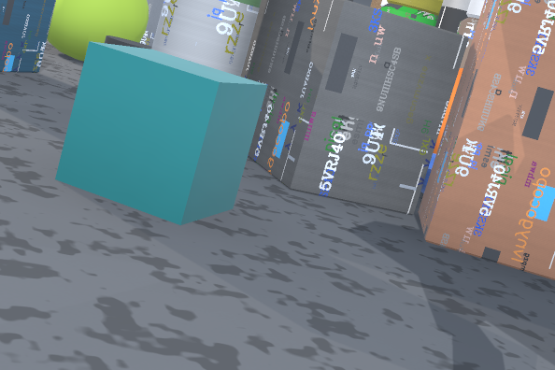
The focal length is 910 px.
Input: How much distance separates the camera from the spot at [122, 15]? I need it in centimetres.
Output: 60.9
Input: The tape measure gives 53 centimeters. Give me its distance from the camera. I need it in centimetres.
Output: 53
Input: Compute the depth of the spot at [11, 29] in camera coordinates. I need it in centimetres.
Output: 40.7
